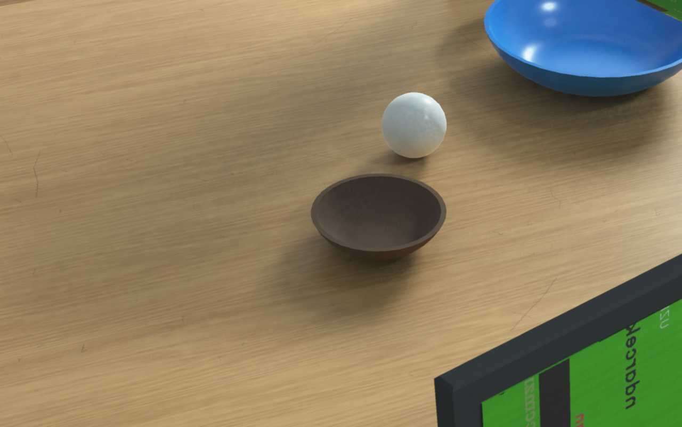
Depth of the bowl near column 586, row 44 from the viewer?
928mm
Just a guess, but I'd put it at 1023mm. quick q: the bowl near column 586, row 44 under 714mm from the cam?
nope
